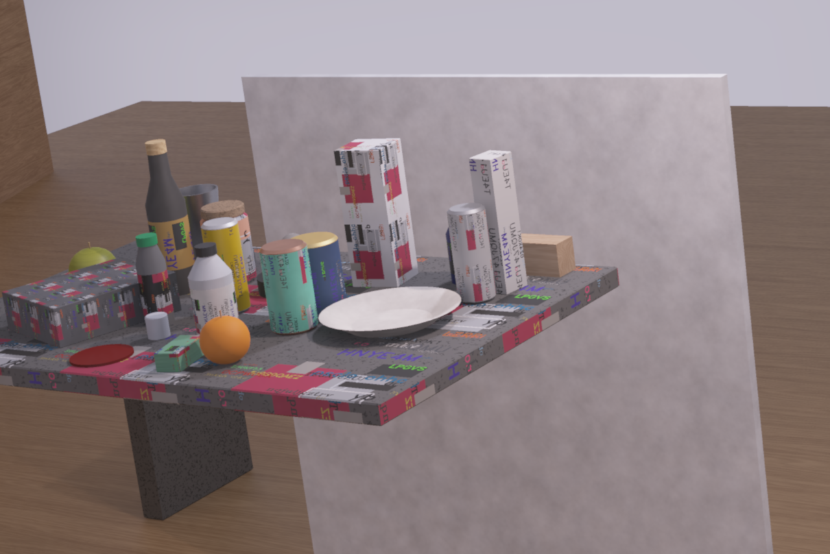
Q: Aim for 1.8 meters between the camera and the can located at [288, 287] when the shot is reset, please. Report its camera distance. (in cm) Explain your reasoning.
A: Physical span ~ 13.2 cm
Opposite edges: (281, 239), (296, 334)
Apparent span = sqrt((296 - 281)**2 + (334 - 239)**2) = 96 px
Focal length ~ 2320 px
Depth = focal length * physical span / apparent span = 2320 * 13.2 / 96 = 319.0 cm
